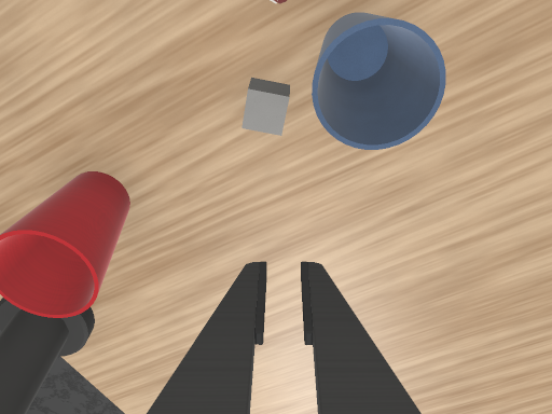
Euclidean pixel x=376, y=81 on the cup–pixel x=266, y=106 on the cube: 0.077 m
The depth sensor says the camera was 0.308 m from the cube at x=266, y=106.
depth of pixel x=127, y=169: 0.37 m
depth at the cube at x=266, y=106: 0.308 m
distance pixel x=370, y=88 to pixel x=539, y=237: 0.213 m
